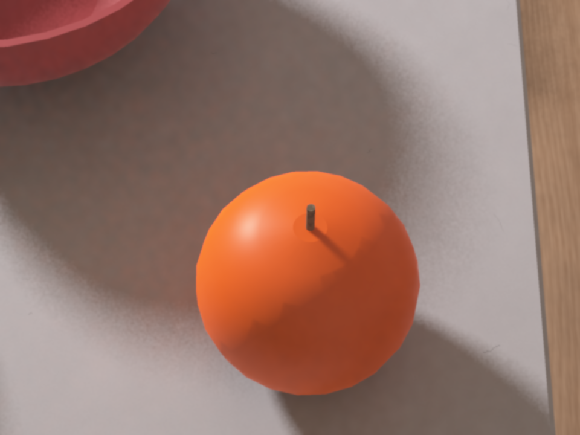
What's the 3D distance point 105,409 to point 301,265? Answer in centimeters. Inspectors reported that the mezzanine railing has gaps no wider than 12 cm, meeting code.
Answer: 8.8 cm
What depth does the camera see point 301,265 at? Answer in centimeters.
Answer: 32.3 cm
